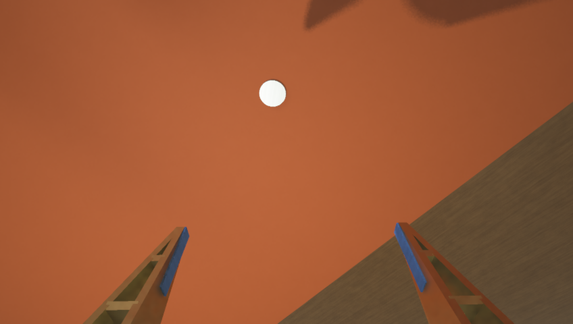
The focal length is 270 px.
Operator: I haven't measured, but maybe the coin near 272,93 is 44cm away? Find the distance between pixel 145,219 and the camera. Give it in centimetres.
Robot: 30
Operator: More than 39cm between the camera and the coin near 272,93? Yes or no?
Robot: No.
